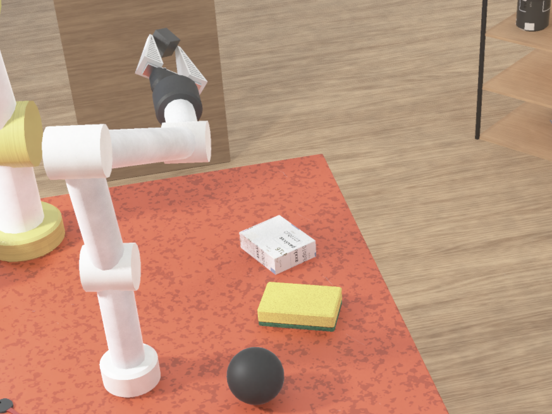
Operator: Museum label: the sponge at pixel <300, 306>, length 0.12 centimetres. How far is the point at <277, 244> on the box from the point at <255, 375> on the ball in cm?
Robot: approximately 30.5 centimetres
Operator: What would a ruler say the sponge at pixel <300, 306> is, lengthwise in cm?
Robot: About 10.2 centimetres, going by the photo. Is 0.12 centimetres a typo?
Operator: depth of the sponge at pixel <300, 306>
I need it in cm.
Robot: approximately 133.5 centimetres
